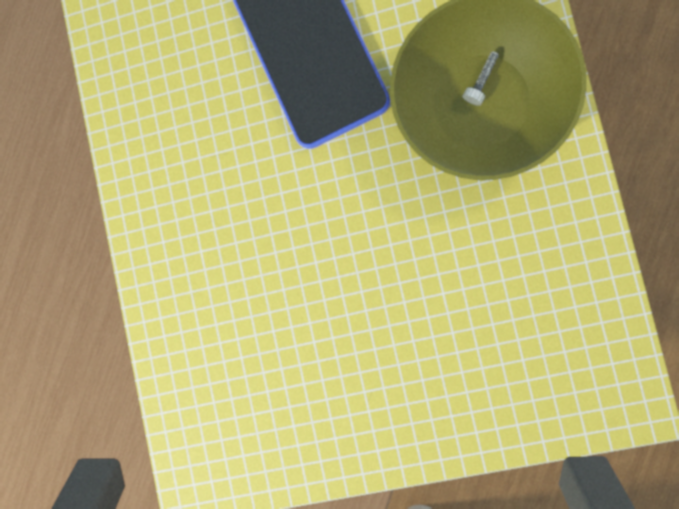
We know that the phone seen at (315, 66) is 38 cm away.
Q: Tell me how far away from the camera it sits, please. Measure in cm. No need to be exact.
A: 38
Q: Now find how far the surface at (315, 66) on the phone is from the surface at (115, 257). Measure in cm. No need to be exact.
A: 19
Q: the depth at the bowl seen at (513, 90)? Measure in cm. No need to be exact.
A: 36
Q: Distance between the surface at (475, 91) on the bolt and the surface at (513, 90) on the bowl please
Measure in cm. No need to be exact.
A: 3
